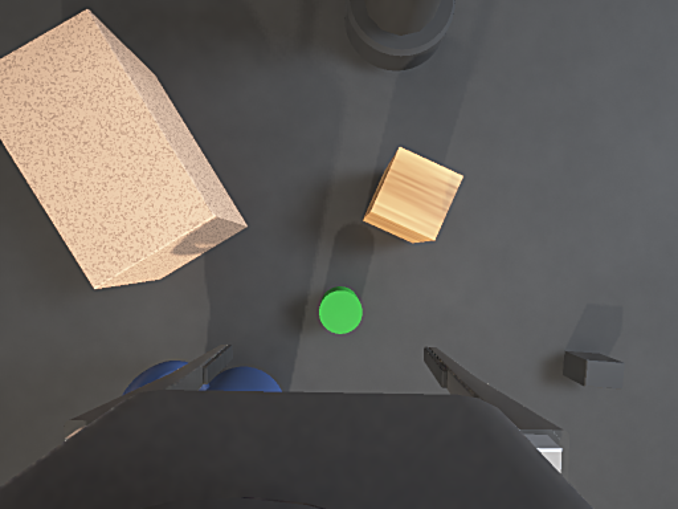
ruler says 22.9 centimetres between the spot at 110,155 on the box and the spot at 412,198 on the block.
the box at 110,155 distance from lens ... 18.7 centimetres
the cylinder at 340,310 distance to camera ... 23.5 centimetres
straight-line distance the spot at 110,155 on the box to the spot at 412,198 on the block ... 22.9 centimetres
